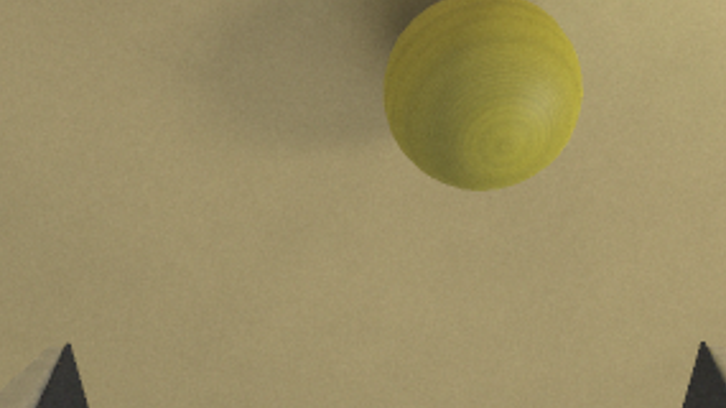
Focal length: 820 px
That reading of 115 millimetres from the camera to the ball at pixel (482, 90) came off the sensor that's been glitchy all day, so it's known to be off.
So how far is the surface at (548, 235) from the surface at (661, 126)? Approximately 40 millimetres
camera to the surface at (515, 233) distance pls Approximately 215 millimetres
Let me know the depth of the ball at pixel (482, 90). Approximately 145 millimetres
